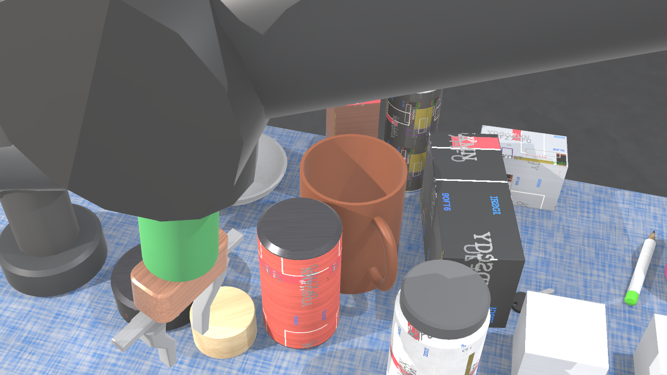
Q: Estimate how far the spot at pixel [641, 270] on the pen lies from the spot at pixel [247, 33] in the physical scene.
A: 21.8 inches
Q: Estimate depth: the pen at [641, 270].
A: 26.9 inches
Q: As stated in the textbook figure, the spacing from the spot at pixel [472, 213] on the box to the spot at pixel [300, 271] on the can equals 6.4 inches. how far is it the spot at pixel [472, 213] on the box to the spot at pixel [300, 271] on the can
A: 6.4 inches
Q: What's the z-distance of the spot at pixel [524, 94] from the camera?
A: 95.1 inches
